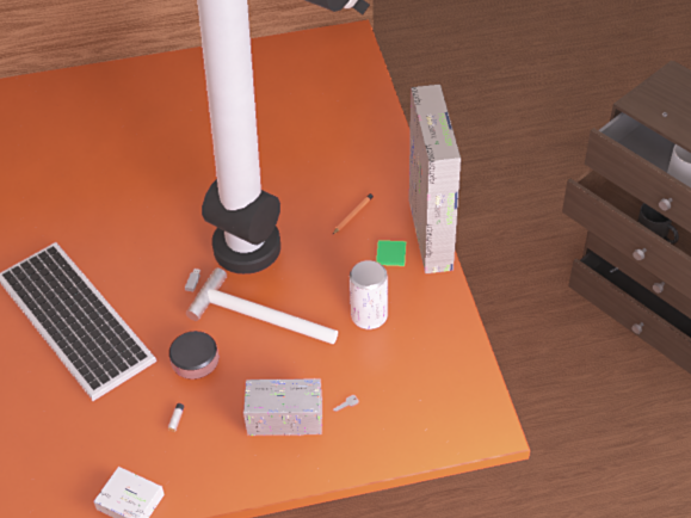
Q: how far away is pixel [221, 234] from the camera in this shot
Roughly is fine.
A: 2.1 meters
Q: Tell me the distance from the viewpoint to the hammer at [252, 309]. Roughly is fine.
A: 2 meters
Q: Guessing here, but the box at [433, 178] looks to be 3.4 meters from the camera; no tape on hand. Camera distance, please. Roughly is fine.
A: 1.9 meters
